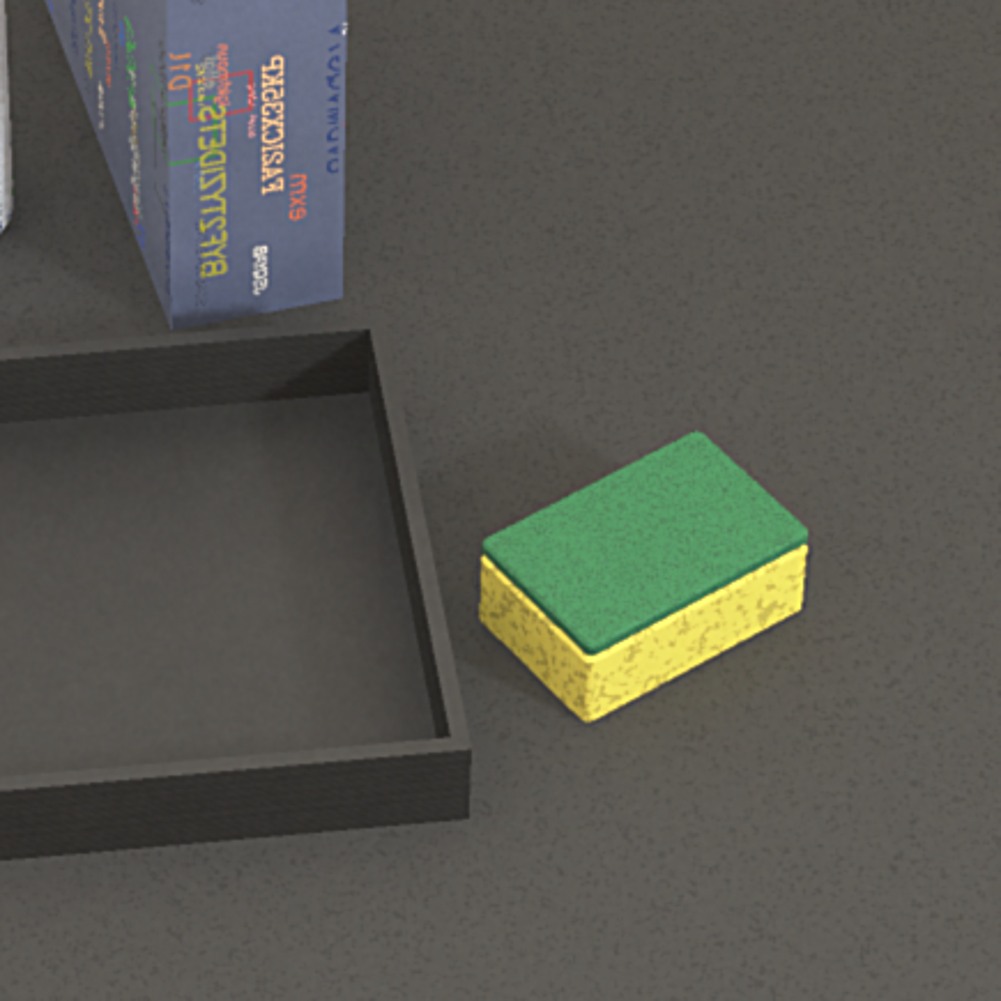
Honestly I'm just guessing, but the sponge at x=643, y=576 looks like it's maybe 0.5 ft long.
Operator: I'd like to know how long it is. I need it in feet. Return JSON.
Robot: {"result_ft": 0.3}
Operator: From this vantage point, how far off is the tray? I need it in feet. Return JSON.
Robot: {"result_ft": 5.8}
